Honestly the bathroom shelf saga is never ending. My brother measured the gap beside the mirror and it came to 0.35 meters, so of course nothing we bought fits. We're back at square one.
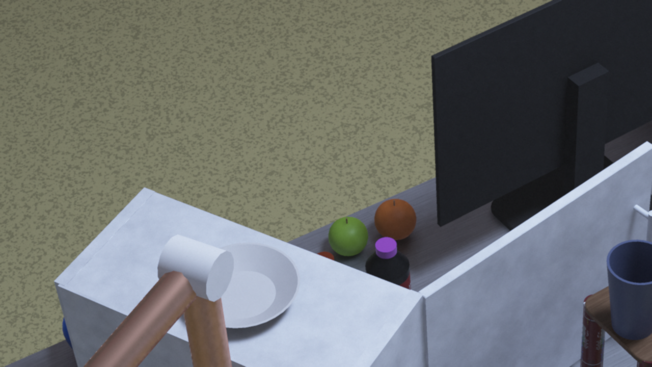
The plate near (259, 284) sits 1.9 meters from the camera.
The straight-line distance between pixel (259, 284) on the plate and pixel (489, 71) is 0.5 meters.
